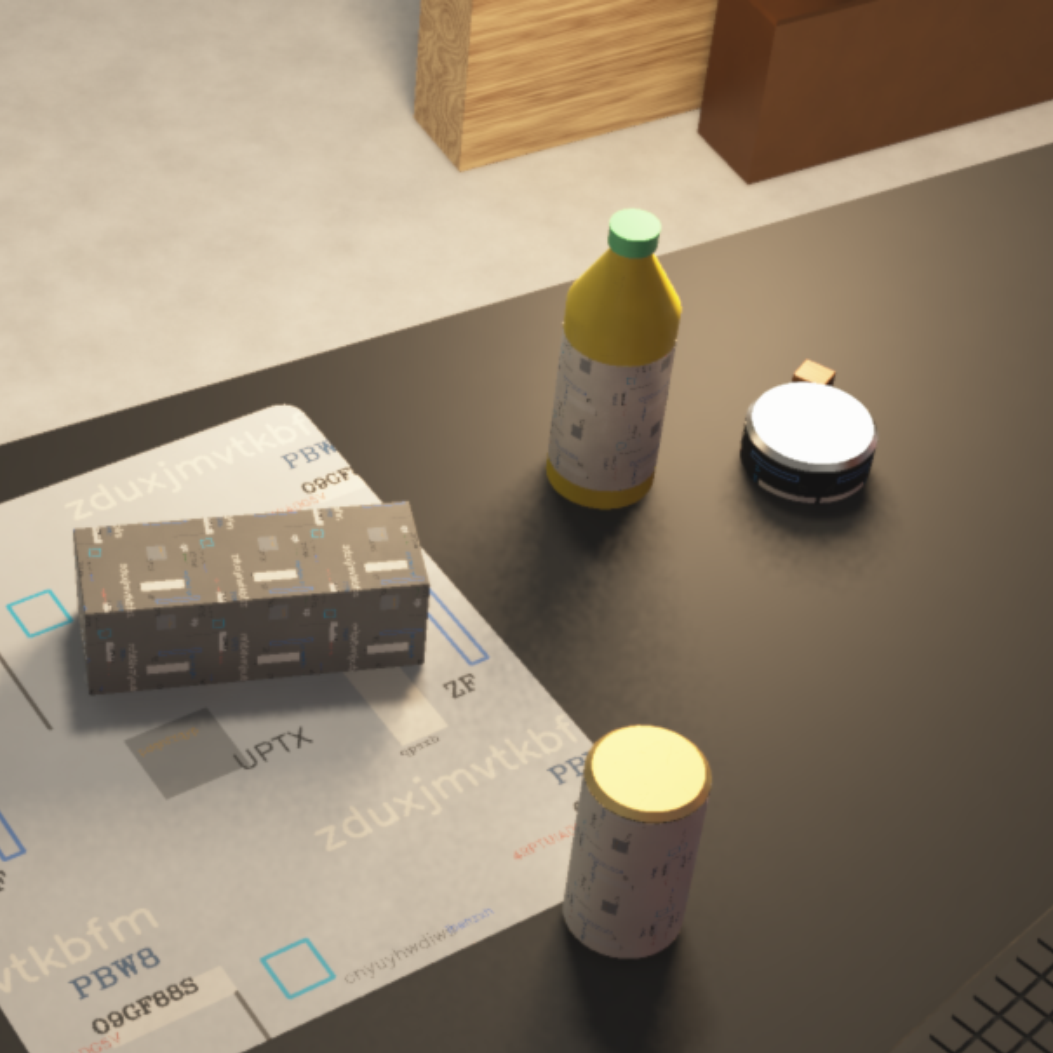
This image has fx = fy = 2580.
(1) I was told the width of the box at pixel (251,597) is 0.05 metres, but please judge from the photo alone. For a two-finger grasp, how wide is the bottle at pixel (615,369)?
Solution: 0.07 metres
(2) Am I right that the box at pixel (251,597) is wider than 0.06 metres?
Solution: yes
